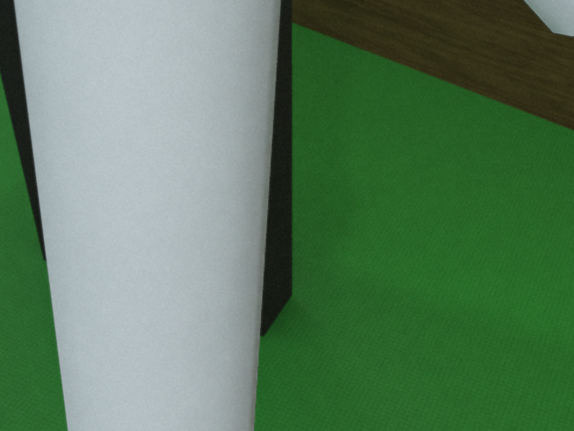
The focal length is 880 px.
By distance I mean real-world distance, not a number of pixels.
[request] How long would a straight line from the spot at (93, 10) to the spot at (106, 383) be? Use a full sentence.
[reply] Between the spot at (93, 10) and the spot at (106, 383), the distance is 11.2 centimetres.
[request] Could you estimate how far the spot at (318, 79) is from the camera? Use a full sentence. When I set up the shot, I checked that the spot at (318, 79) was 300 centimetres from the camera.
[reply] Seen from the camera, the spot at (318, 79) lies at a depth of 300 centimetres.
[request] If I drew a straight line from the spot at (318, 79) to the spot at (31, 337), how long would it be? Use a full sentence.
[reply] Going straight from the spot at (318, 79) to the spot at (31, 337) covers 139.3 centimetres.
